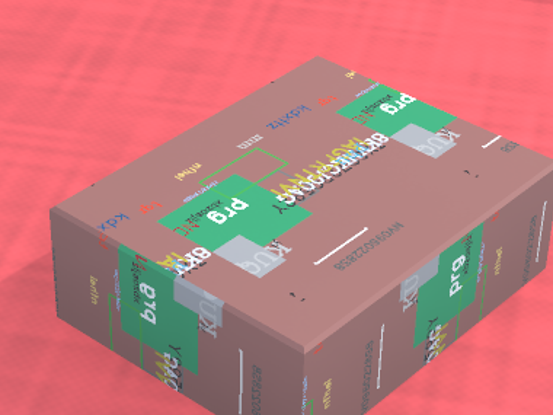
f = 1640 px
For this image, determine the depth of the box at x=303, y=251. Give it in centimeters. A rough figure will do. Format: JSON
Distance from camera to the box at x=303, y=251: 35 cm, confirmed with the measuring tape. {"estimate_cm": 35}
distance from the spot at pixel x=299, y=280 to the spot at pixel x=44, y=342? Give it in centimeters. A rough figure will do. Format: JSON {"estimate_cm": 7}
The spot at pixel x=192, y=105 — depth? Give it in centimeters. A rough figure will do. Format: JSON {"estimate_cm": 46}
